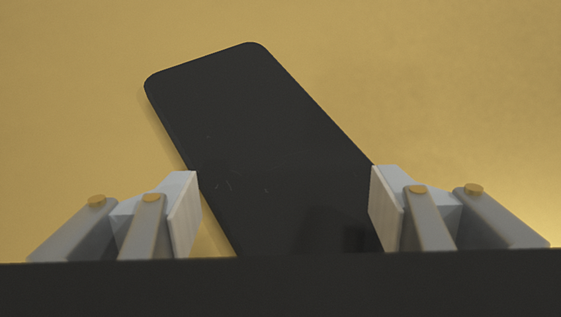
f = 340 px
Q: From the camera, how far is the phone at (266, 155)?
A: 14.4 centimetres.
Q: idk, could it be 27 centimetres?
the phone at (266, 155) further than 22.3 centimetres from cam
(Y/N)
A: N.
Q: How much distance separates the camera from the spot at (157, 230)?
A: 8 centimetres.
